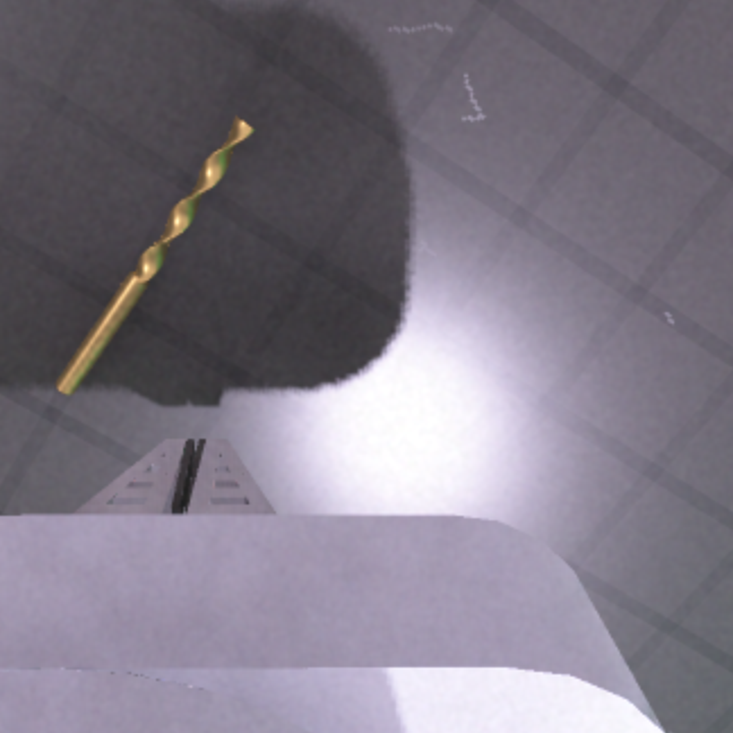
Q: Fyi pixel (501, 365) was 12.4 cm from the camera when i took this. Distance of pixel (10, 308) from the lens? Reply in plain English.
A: Pixel (10, 308) has a depth from the camera of 11.3 cm.
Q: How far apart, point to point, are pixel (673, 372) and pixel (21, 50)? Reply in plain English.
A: Pixel (673, 372) and pixel (21, 50) are 11 cm apart.
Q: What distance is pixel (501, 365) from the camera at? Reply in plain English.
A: The camera sees pixel (501, 365) at a depth of 12.4 cm.
